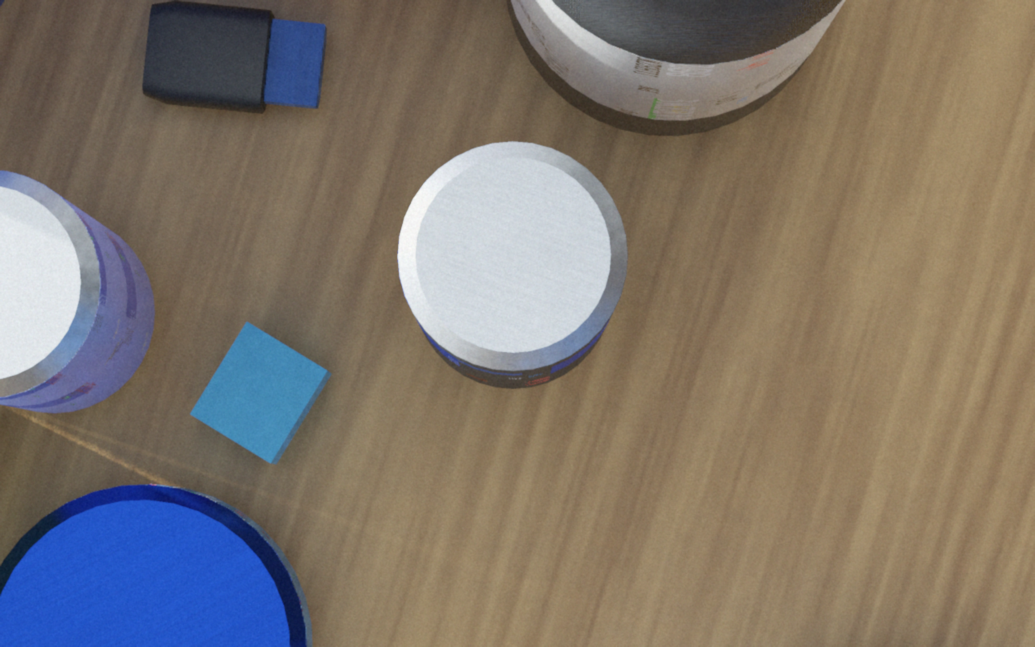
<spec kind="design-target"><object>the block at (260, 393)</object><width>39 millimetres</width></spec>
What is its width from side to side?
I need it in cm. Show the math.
Distance from the camera ≈ 93.3 cm
Opposite edges: (218, 368), (303, 419)
Size in the image = sqrt((303 - 218)^2 + (419 - 368)^2) = 99 px
Focal length ≈ 3580 px
Actual size = distance from the camera * size in the image / focal length = 93.3 * 99 / 3580 = 2.6 cm
